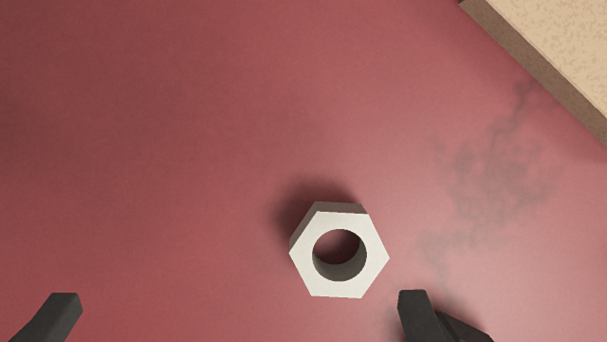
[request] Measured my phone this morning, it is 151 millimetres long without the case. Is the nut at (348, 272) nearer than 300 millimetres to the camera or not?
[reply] Yes
